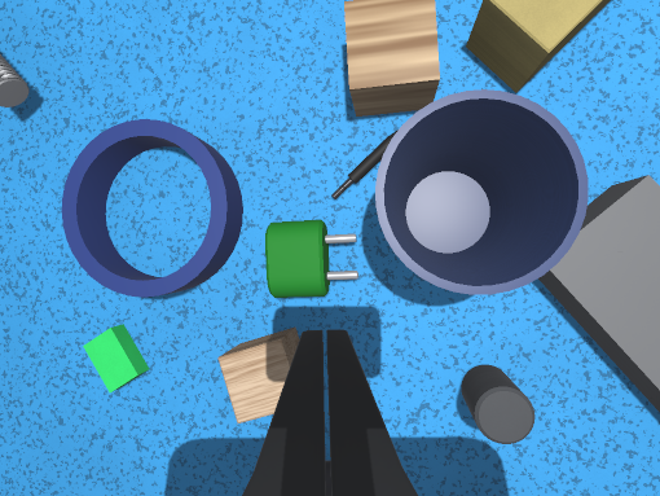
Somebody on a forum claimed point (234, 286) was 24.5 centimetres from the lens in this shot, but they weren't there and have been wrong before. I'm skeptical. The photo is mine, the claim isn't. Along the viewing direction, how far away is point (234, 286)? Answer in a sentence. The depth at point (234, 286) is 24.2 centimetres.
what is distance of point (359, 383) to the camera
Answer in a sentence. Seen from the camera, point (359, 383) lies at a depth of 10.3 centimetres.
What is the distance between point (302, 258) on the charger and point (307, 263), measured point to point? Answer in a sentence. Point (302, 258) on the charger and point (307, 263) are 0.4 centimetres apart.
